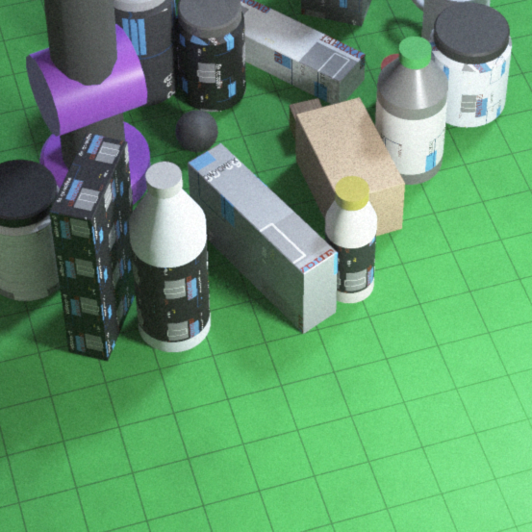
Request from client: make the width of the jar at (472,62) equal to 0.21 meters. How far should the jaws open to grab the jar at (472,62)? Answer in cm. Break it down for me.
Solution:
Distance from the camera: about 197.5 cm
Endpoints: (437, 64), (509, 64)
Size in pixels = 509 - 437 = 72 px
Focal length: about 2040 px
Real size = distance from the camera * size in pixels / focal length = 197.5 * 72 / 2040 = 7.0 cm
